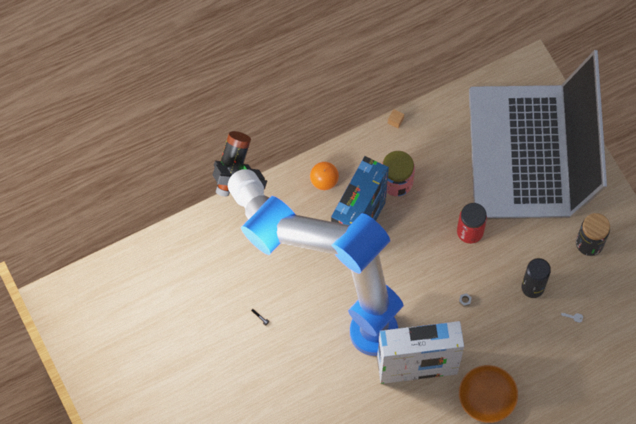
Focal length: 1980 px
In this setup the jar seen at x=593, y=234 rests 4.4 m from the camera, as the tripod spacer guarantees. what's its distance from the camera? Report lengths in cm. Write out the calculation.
Depth = 440.0 cm (as stated)
Answer: 440.0 cm
